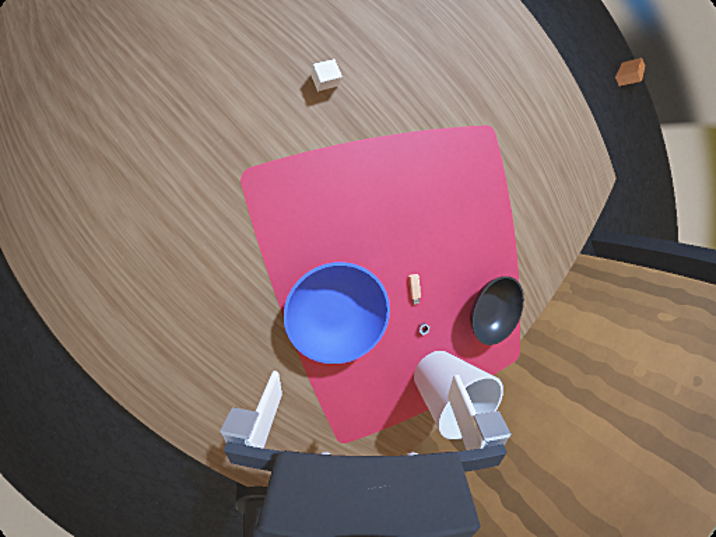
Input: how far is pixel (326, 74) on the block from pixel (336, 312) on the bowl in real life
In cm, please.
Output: roughly 24.2 centimetres
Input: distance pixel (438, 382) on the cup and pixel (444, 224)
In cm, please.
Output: Just about 17.8 centimetres.
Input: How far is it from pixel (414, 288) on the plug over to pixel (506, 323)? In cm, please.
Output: It's about 15.8 centimetres.
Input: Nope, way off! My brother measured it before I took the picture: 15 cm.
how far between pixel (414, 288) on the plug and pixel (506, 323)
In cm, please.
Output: I'll go with the given 15 centimetres.
